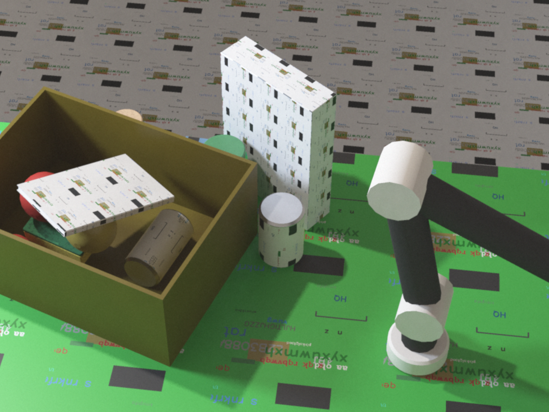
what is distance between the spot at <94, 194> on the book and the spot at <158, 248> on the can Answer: 0.14 m
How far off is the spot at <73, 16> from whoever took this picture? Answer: 3.72 m
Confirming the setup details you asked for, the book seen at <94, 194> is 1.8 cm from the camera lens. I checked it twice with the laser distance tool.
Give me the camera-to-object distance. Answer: About 1.79 m, going by the photo. Is 1.8 cm a typo?
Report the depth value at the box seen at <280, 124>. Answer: 1.82 m
